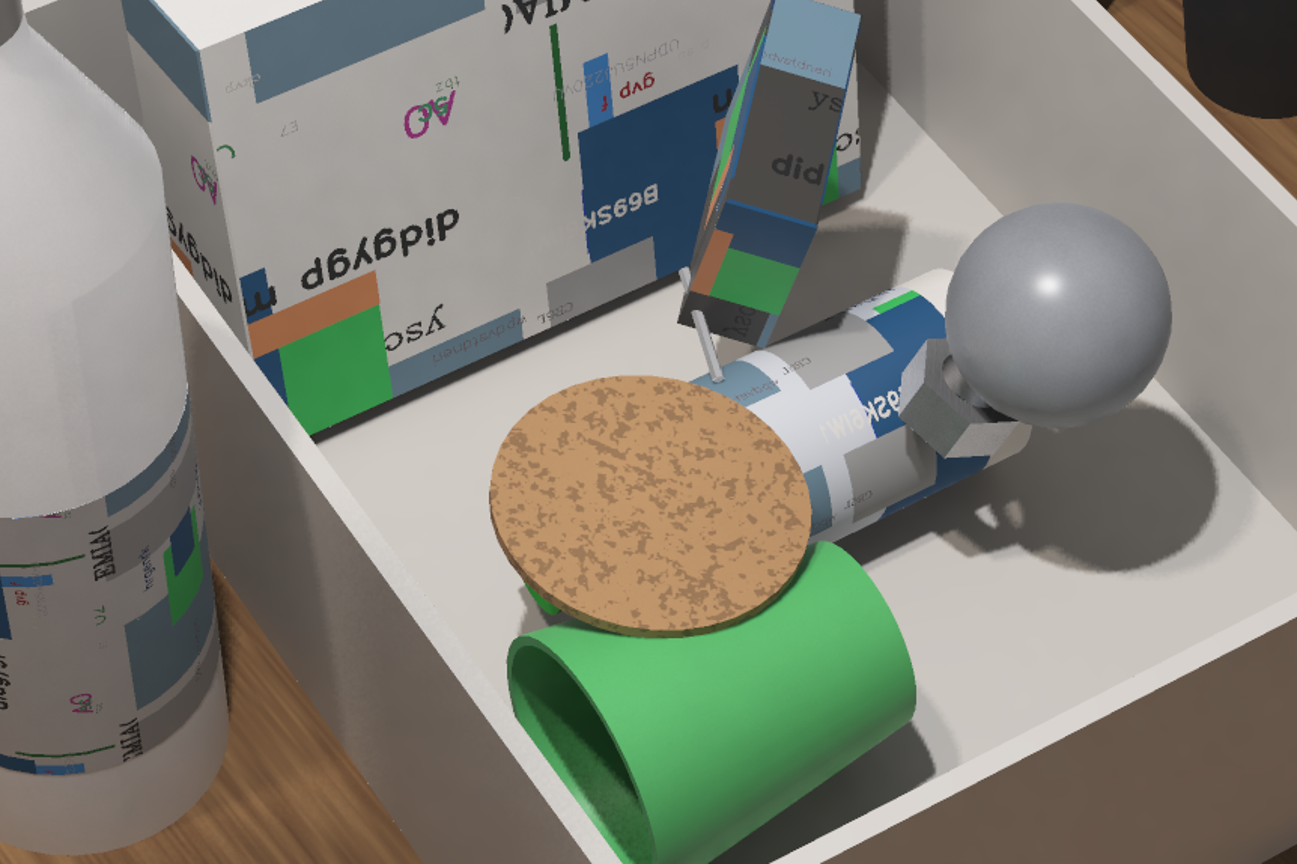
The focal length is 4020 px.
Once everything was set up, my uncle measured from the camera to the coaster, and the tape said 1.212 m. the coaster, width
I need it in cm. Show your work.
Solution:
Distance = 121.2 cm (your figure)
Edge pixels: (489, 506), (810, 506)
Size in pixels = 810 - 489 = 321 px
True size = distance * size in pixels / focal length = 121.2 * 321 / 4020 = 9.7 cm
